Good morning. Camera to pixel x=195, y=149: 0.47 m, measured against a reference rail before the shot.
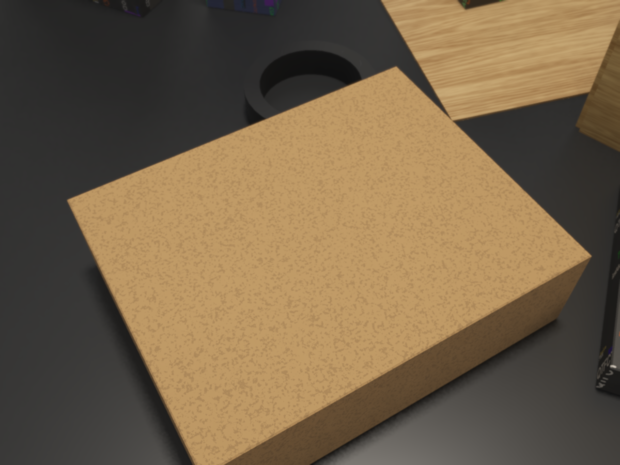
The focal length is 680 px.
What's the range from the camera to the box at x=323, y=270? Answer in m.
0.408 meters
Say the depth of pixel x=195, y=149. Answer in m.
0.47 meters
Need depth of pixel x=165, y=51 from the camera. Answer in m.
0.655 meters
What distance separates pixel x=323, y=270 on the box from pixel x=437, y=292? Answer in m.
0.069 meters
